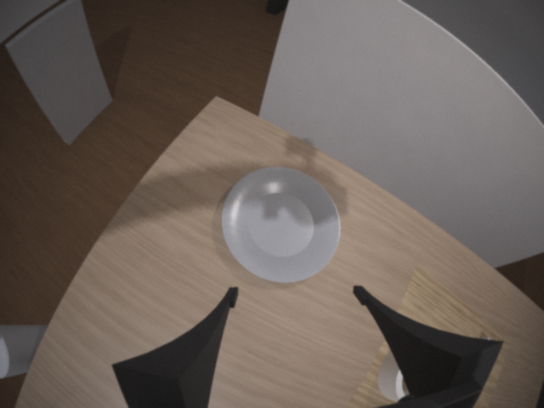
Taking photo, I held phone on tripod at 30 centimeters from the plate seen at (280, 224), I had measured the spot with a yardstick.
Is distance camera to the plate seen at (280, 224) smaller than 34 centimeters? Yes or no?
yes
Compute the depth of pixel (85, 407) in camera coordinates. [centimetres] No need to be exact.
17 centimeters
